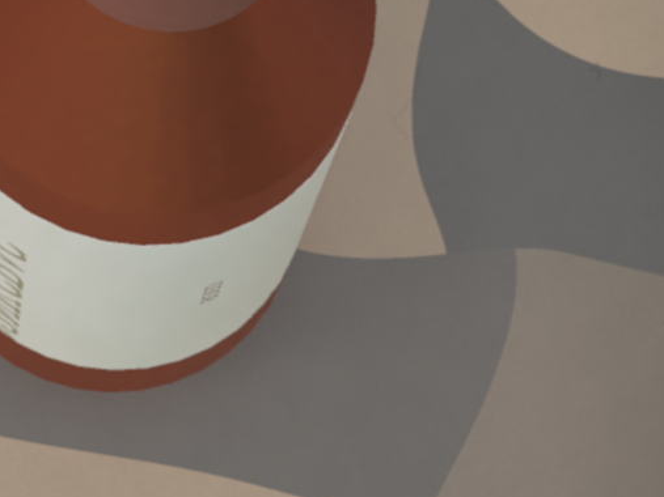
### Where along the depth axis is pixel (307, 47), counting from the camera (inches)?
About 15.5 inches

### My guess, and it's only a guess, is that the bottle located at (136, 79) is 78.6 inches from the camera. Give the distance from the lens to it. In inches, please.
About 15.1 inches

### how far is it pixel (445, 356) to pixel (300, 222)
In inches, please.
About 2.3 inches

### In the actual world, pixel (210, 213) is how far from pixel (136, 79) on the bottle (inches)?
About 1 inch

